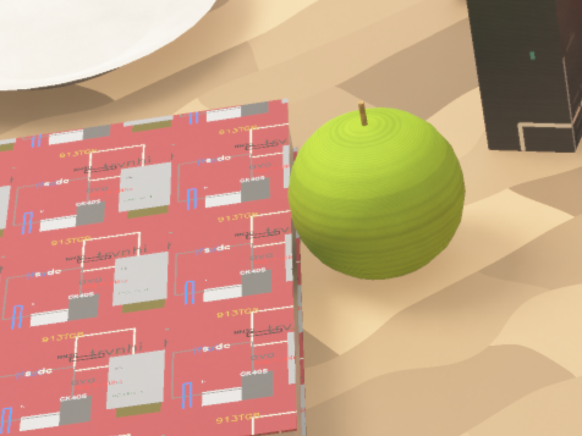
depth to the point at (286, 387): 1.145 metres
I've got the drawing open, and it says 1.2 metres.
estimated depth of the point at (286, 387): 1.2 metres
